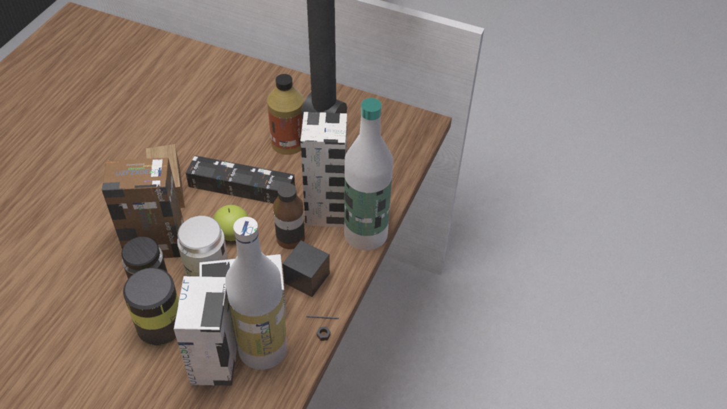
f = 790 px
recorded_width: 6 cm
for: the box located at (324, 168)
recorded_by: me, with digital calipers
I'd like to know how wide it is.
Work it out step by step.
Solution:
Real span: about 6.0 cm (given)
Answer: 6.0 cm
